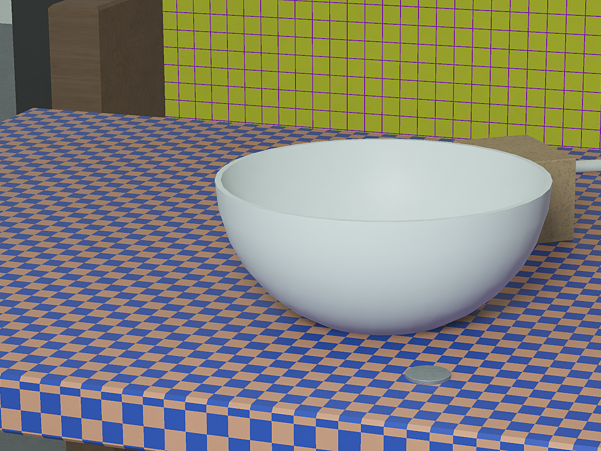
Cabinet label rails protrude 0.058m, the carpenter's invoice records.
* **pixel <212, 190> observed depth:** 1.265m
